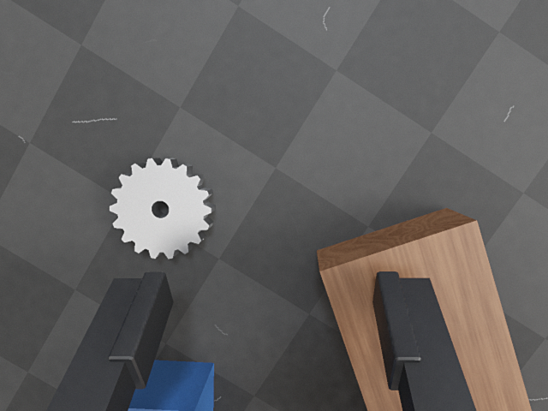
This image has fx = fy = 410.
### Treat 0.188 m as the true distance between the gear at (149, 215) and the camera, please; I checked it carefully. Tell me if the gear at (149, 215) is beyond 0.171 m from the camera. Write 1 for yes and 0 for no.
1

